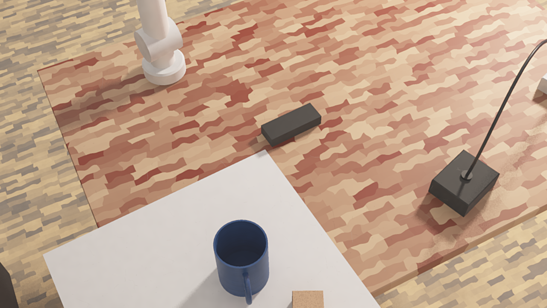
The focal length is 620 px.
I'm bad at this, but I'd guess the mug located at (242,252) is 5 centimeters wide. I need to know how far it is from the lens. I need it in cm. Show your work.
Actual span ~ 8.6 cm
Edge pixels: (216, 263), (268, 261)
Span in the image = sqrt((268 - 216)**2 + (263 - 261)**2) = 52 px
Distance from the camera = focal length * actual span / span in the image = 620 * 8.6 / 52 = 102.5 cm
